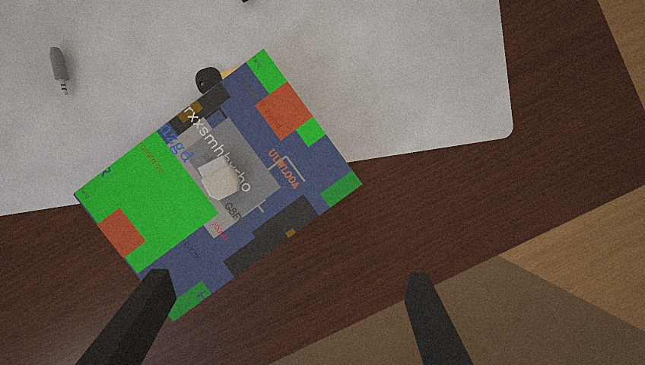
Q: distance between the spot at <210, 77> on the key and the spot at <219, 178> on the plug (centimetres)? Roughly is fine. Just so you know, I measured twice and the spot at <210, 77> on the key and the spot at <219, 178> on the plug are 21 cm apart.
21 cm.
